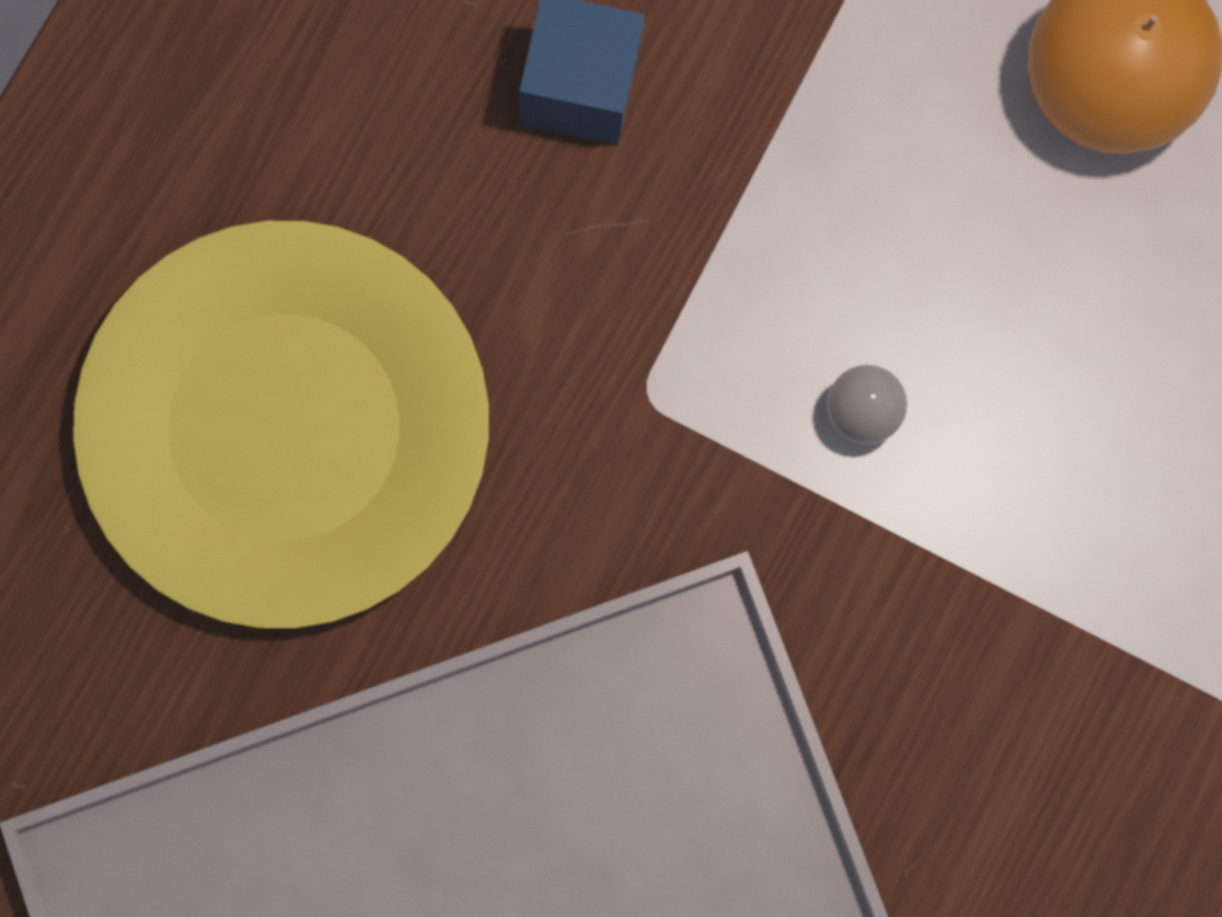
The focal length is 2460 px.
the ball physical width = 3 cm
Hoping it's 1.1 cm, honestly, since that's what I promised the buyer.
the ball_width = 3 cm
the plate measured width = 16 cm
